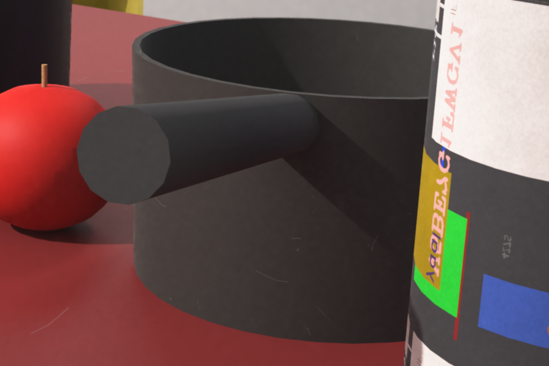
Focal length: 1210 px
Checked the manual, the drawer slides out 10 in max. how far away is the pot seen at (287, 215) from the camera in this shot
about 17.4 in
